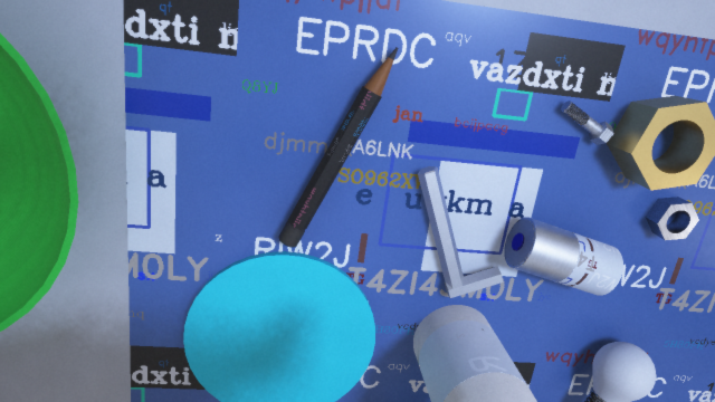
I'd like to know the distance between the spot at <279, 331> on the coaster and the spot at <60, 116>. ~14.1 cm
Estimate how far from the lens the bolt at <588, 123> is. About 23.8 cm.
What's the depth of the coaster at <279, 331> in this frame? About 26.2 cm.
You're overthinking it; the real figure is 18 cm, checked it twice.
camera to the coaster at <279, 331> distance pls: You said it's 18 cm.
